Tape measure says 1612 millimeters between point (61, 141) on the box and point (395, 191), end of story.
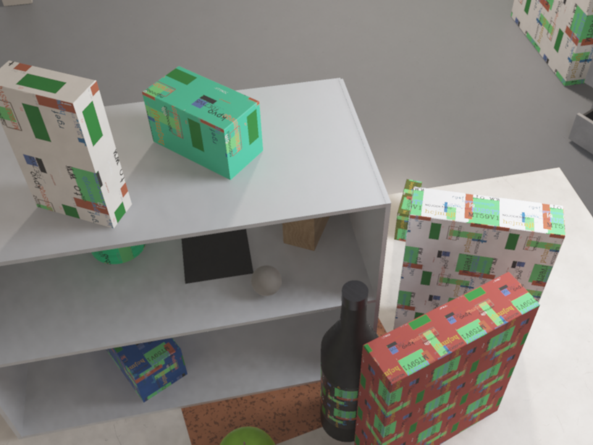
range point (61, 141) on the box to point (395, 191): 1612 millimeters.
